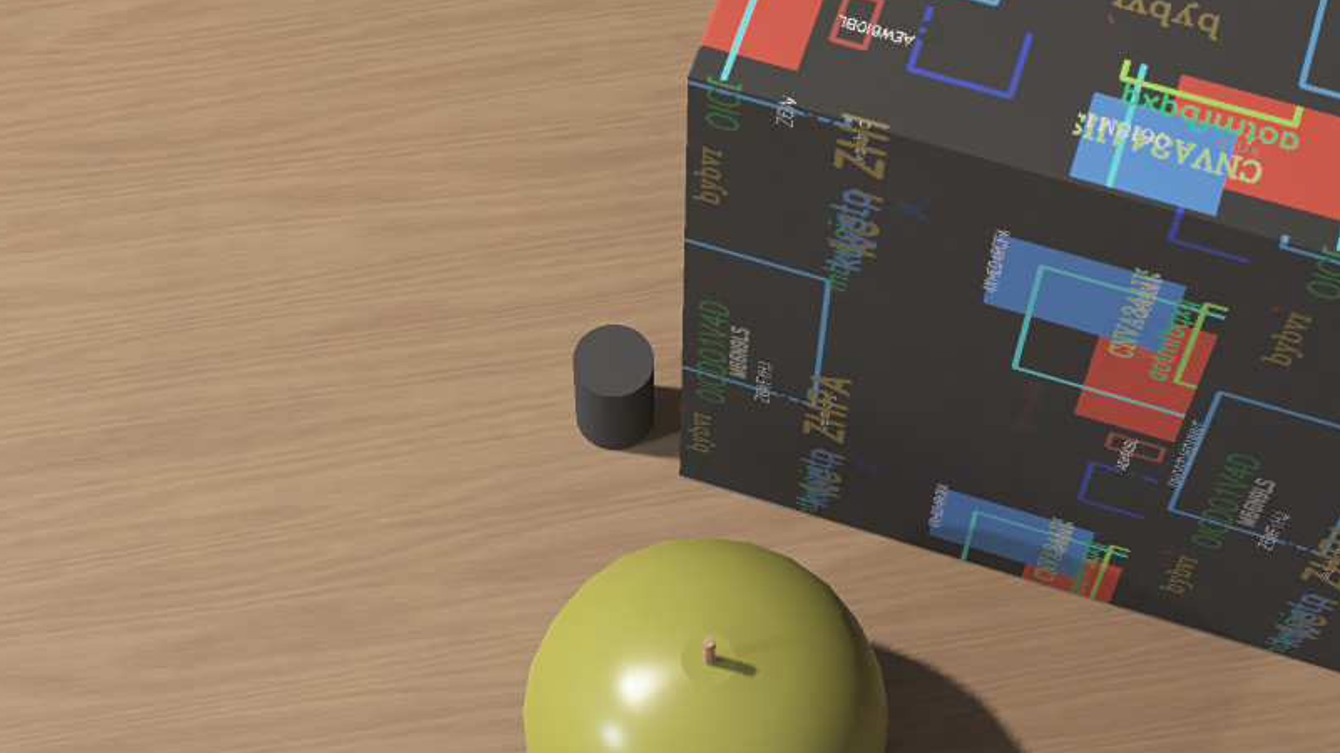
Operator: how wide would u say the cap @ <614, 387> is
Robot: approximately 0.7 in
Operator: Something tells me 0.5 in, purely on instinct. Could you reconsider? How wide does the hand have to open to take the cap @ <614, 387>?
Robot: approximately 0.7 in
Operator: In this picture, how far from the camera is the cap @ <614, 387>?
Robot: approximately 23.9 in
